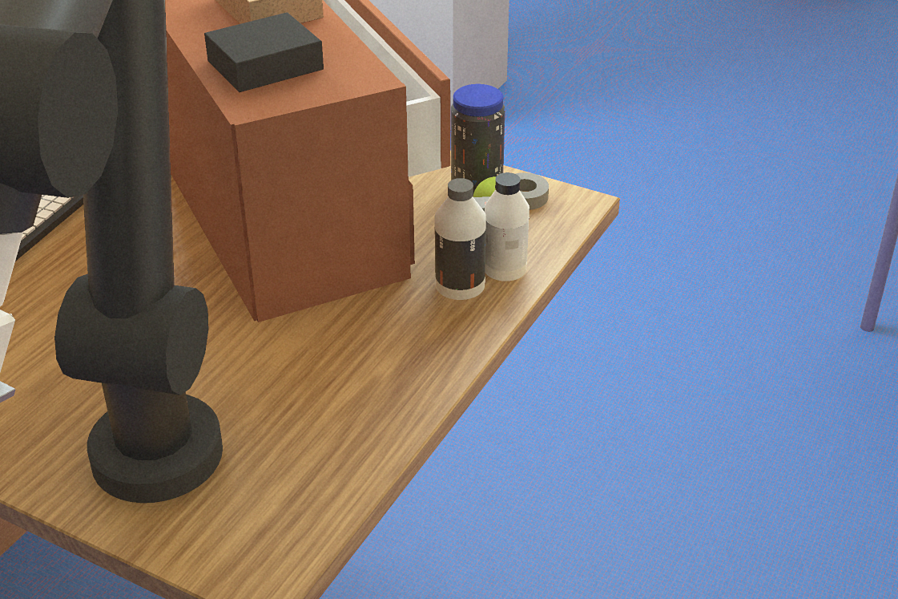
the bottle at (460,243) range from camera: 1.48 metres
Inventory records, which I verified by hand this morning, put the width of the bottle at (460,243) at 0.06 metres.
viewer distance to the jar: 1.67 metres
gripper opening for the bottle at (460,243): 0.06 metres
